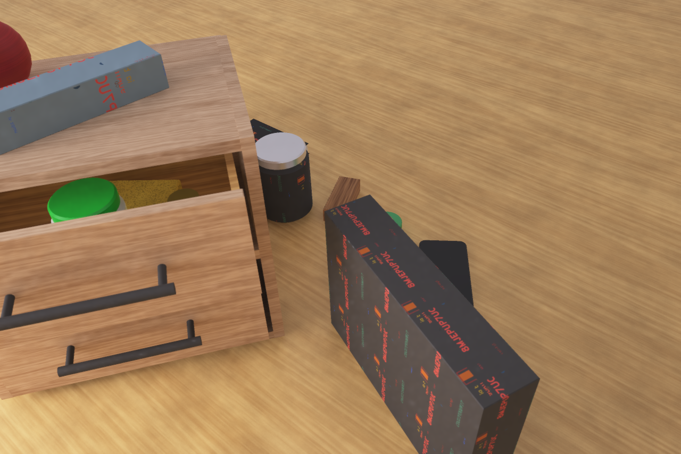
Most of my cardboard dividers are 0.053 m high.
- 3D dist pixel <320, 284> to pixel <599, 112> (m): 0.669
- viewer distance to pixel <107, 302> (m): 0.503
